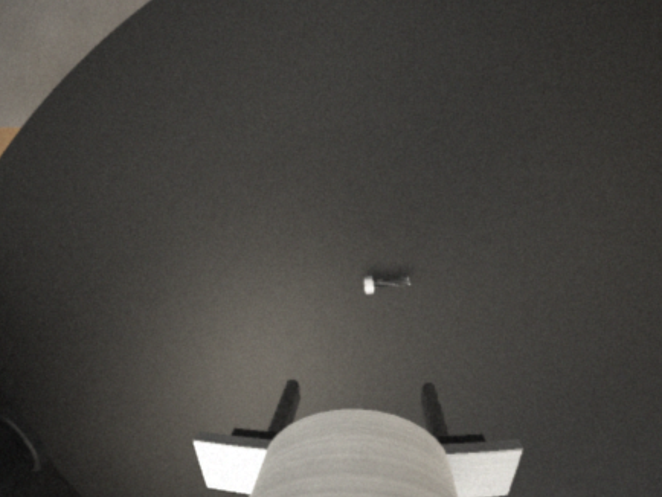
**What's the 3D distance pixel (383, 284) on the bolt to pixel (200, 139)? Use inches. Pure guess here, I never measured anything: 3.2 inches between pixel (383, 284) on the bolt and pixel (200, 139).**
6.1 inches

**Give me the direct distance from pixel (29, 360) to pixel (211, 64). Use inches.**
13.4 inches

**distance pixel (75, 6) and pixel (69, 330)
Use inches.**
18 inches

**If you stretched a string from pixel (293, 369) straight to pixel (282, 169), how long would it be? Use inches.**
5.5 inches

